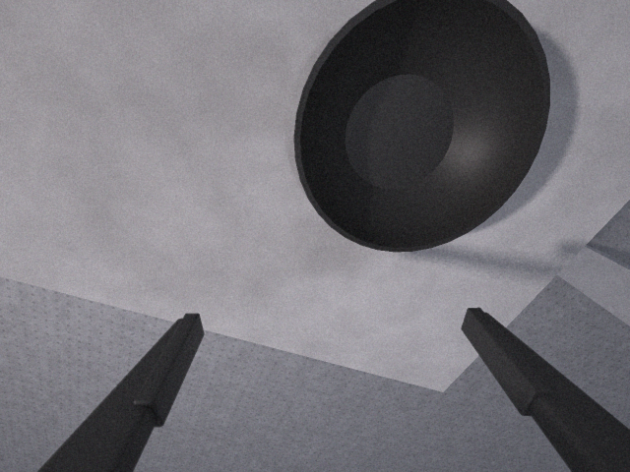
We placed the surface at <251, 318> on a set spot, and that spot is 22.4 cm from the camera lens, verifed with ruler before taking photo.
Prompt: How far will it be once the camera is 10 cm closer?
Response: 12.4 cm

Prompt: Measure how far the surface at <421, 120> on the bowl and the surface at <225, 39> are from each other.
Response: 11.4 cm

